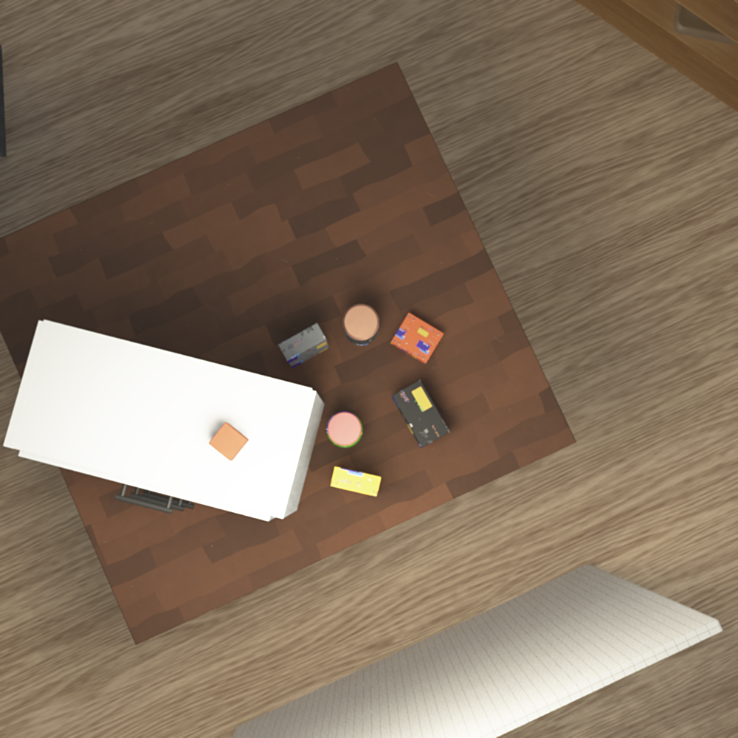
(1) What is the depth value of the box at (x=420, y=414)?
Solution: 7.7ft.
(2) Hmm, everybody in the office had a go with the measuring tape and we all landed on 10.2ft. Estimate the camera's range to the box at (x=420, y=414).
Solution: 10.2ft.
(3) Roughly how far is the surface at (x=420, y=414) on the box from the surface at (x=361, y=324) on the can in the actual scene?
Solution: 1ft.
